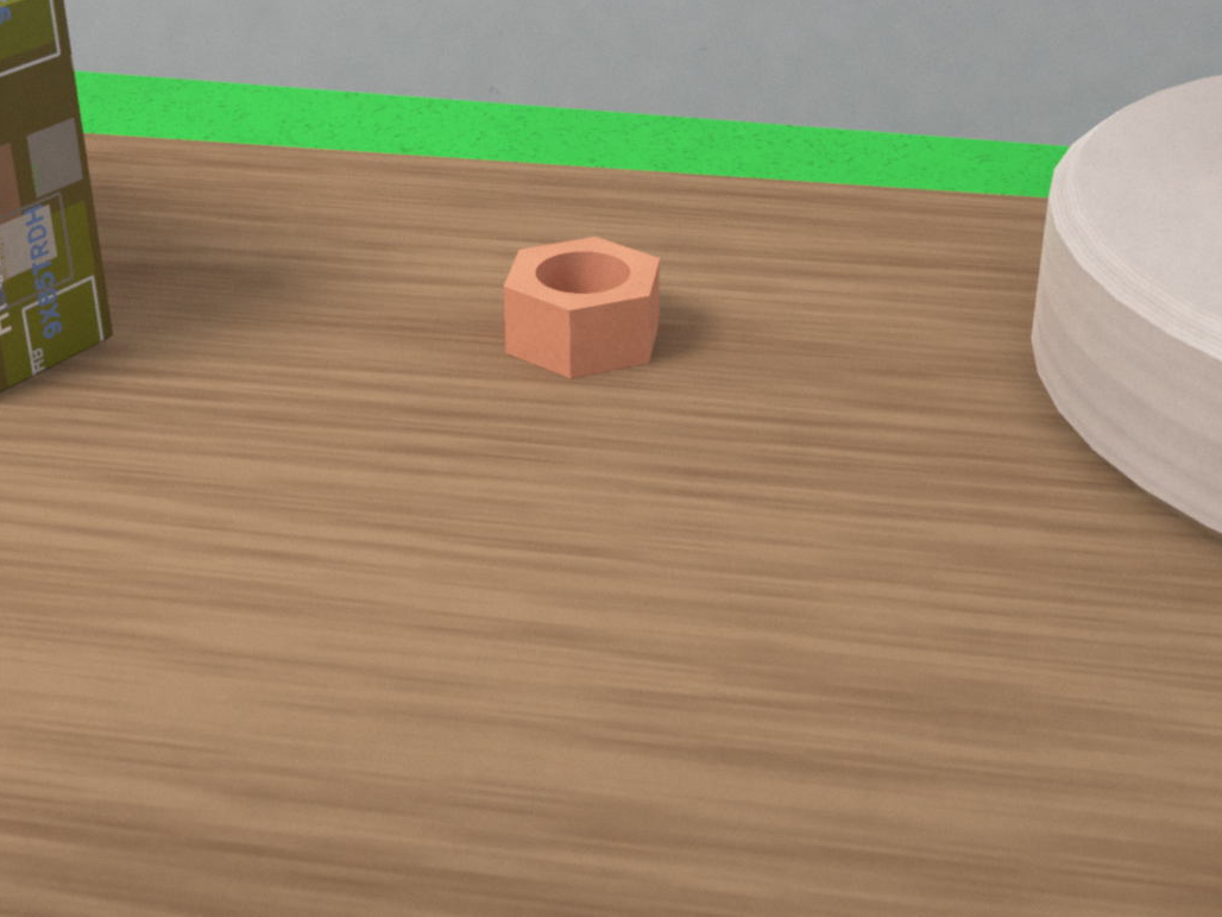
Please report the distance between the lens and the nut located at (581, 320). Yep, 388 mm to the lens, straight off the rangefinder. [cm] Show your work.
Depth = 38.8 cm (given)
Answer: 38.8 cm
